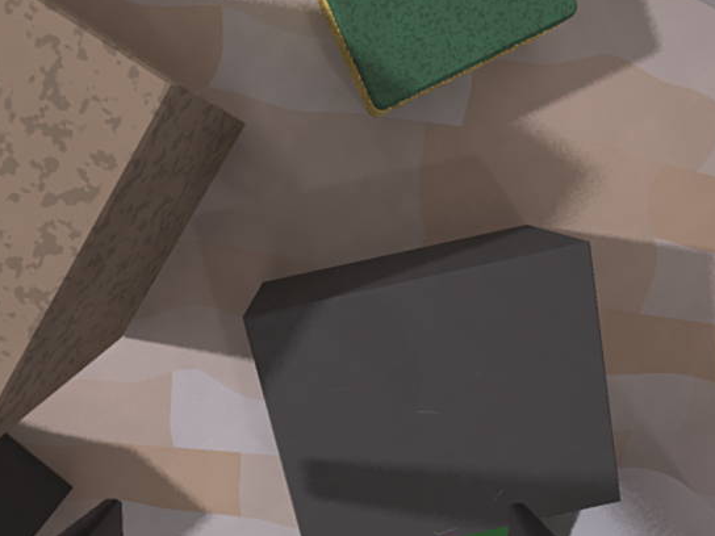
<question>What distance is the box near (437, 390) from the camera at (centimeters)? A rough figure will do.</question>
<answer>14 centimetres</answer>
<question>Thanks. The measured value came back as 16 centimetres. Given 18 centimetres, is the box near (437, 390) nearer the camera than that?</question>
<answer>yes</answer>
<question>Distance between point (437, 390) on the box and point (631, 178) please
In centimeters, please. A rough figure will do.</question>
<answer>12 centimetres</answer>
